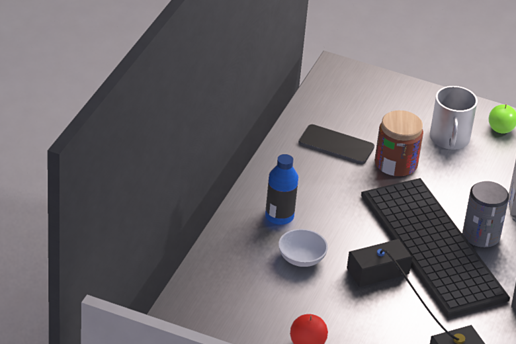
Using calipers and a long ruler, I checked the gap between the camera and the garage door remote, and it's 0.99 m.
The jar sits 3.5 m from the camera.
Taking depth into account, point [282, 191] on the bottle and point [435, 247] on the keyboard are 0.3 m apart.
